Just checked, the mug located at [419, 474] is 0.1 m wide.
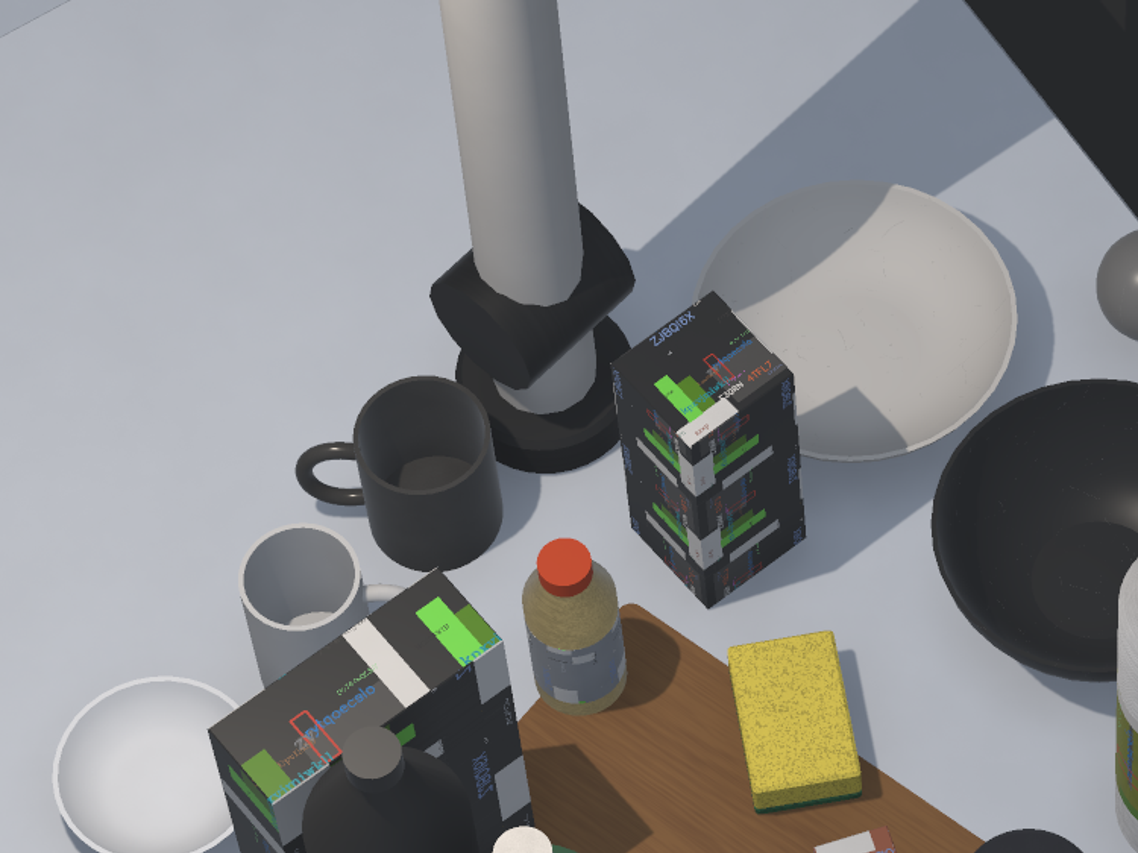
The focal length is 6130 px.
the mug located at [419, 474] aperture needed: 0.1 m.
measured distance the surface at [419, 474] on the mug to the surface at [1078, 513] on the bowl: 0.36 m.
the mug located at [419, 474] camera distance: 3.31 m.
